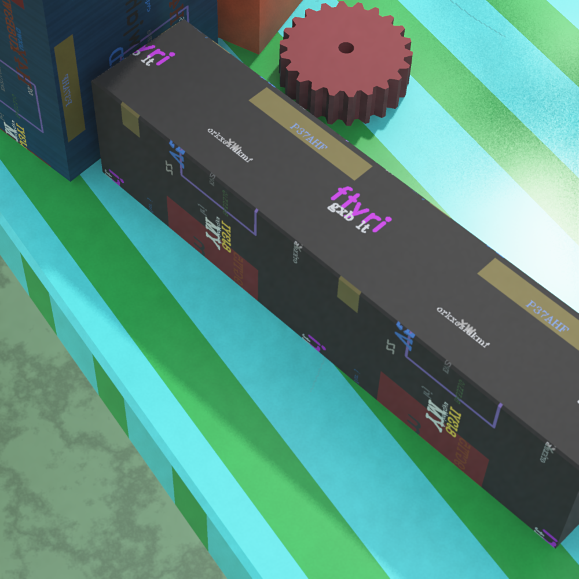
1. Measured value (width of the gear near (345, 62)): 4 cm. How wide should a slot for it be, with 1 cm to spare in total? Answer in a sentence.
That comes to 5 cm.
